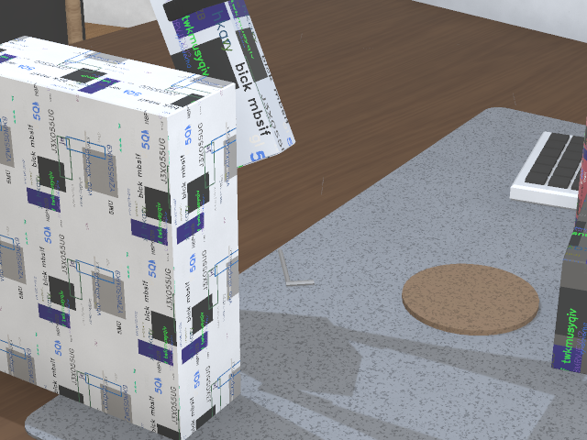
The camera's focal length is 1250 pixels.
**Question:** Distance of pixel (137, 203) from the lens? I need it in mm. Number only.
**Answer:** 673

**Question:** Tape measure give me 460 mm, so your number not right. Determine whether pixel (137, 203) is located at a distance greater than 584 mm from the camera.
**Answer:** No

